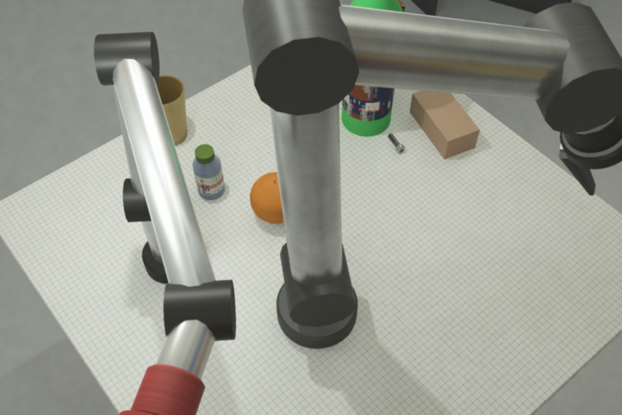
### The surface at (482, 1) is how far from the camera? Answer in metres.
Roughly 2.46 m from the viewpoint.

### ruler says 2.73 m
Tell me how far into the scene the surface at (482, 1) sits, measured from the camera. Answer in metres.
The camera is 2.73 m from the surface at (482, 1).

